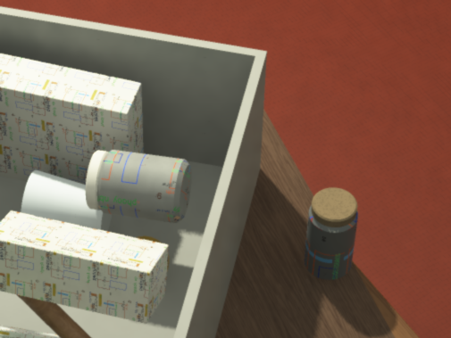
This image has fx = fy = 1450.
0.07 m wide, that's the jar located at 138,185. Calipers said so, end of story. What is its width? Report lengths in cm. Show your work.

Real size = 7.0 cm (as stated)
There's nothing to calculate: the width is 7.0 cm.
